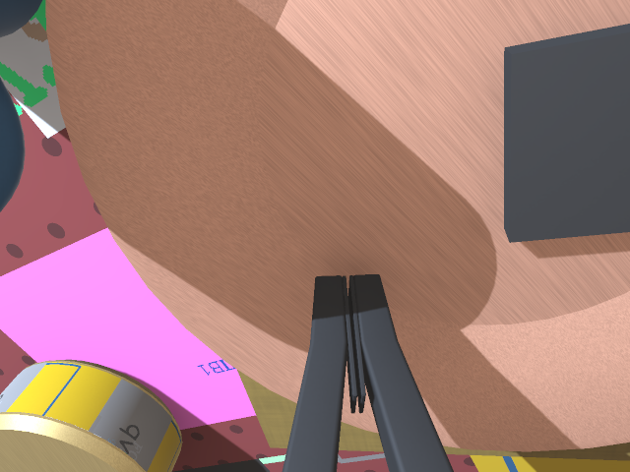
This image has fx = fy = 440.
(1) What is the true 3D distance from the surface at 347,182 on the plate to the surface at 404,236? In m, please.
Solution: approximately 0.024 m
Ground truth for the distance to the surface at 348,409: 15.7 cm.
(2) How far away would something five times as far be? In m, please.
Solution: 0.785 m
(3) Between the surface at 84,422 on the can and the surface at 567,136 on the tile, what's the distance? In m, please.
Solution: approximately 0.191 m
